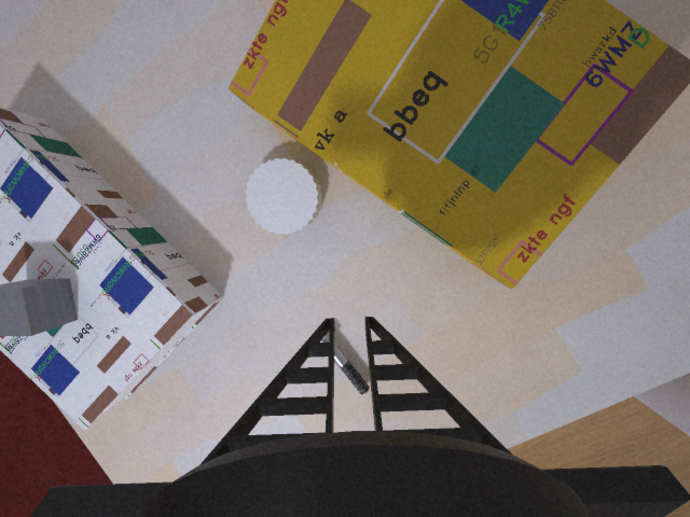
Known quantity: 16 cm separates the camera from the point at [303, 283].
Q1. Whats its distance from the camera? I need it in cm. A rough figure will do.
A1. That's given as 16 cm.

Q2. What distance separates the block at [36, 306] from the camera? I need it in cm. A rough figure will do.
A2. That's 13 cm.

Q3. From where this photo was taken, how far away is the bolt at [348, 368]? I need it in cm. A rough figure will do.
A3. The depth is 16 cm.

